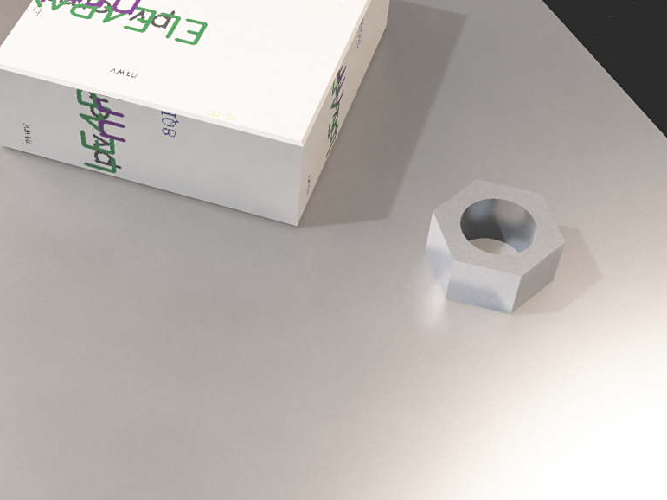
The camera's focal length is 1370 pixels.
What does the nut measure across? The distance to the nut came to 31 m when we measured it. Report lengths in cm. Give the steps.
31 m can't be right, so I'll go by the picture.
Depth ≈ 30.7 cm
Edge pixels: (429, 231), (558, 261)
Span in the image = sqrt((558 - 429)^2 + (261 - 231)^2) = 132 px
Actual span = depth * span in the image / focal length = 30.7 * 132 / 1370 = 3.0 cm
